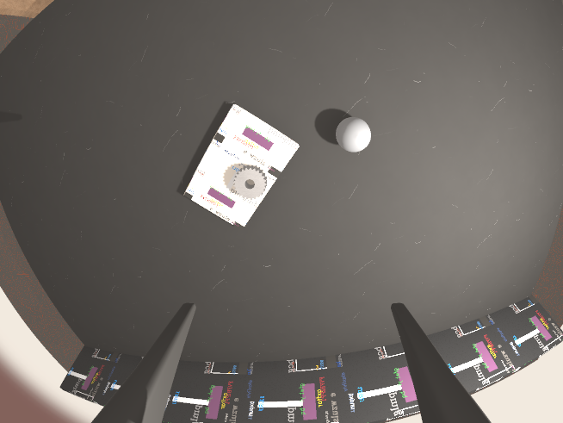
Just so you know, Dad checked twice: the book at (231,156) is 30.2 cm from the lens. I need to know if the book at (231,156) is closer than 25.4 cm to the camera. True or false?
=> false
